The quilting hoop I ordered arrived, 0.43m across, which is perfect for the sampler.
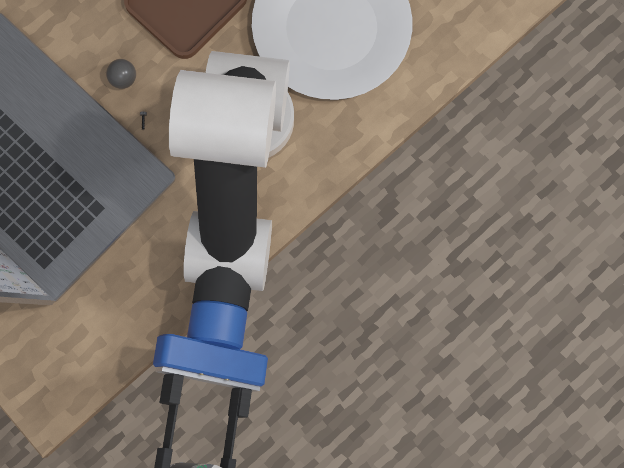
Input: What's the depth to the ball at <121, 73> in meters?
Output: 1.32m
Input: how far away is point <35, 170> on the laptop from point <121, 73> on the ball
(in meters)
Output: 0.17m
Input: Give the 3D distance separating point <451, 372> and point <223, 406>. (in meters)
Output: 0.49m
